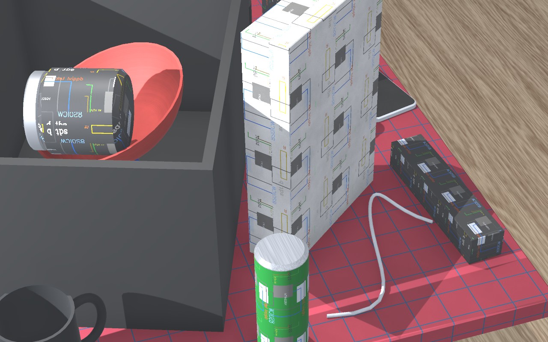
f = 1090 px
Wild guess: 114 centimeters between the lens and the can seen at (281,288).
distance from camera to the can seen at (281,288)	105 centimeters
